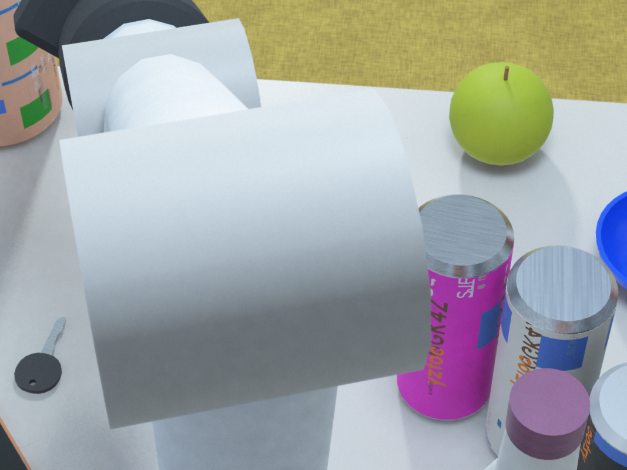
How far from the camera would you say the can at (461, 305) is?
76 cm
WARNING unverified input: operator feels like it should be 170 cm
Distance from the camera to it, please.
76 cm
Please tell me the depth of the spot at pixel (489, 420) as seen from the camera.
81.8 cm
